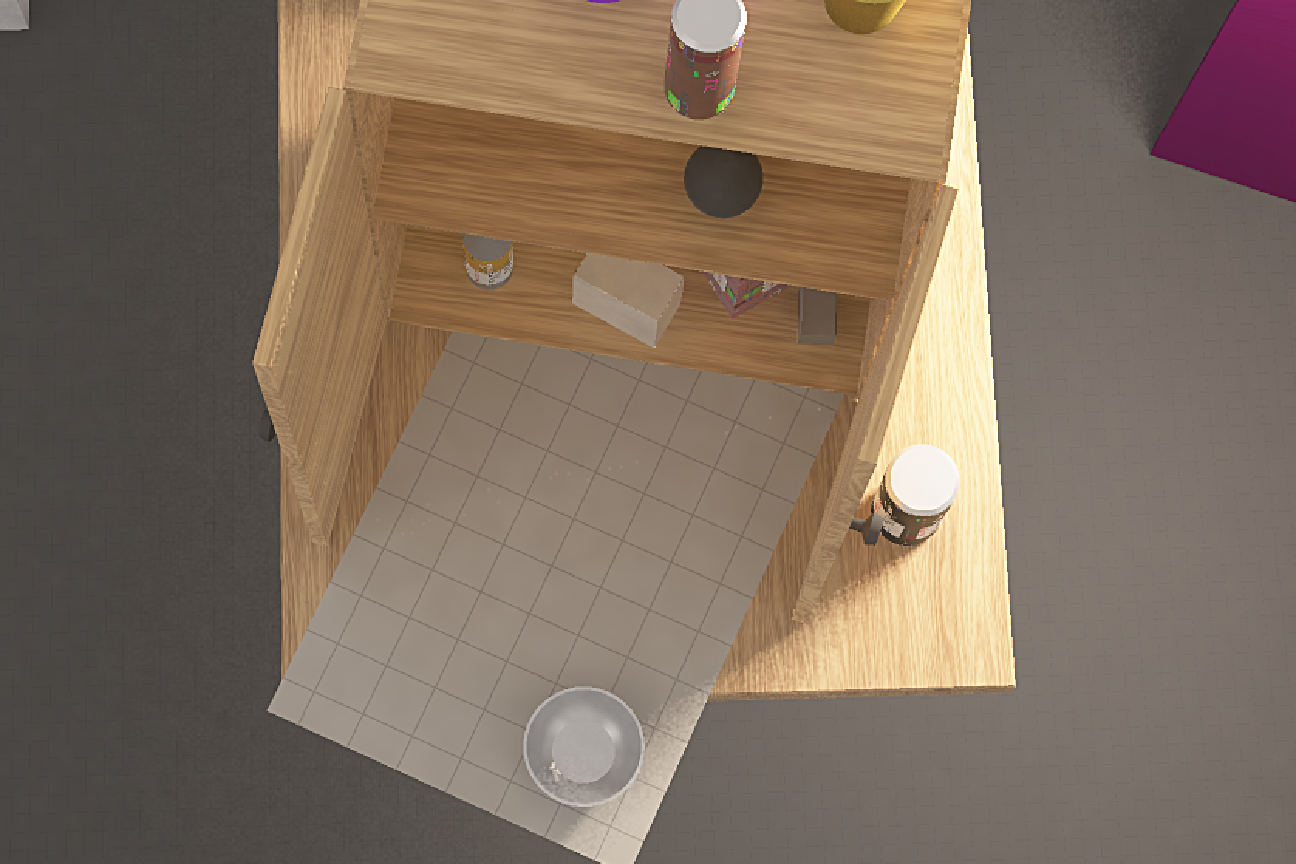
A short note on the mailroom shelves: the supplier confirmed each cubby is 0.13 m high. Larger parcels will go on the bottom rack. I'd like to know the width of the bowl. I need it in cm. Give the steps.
Depth ≈ 253.7 cm
Edges: (530, 773), (636, 720)
Apparent span = √((636 - 530)² + (773 - 720)²) = 119 px
Focal length ≈ 2810 px
Physical span = depth · apparent span / focal length = 253.7 · 119 / 2810 = 10.7 cm
